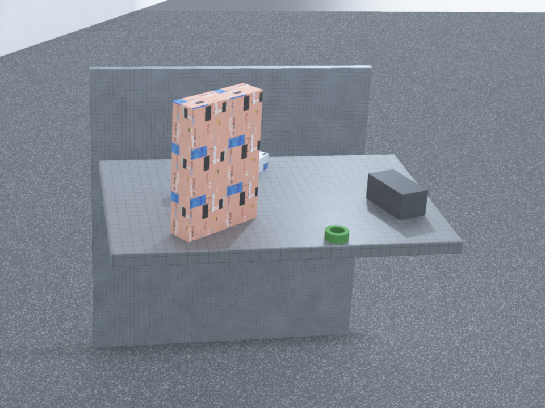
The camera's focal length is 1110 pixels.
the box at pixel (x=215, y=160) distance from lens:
7.4 ft.
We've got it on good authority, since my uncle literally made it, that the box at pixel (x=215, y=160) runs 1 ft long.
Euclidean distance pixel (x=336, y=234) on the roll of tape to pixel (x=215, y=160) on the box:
1 ft.
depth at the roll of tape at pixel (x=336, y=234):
7.7 ft.
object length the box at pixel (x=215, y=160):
1 ft.
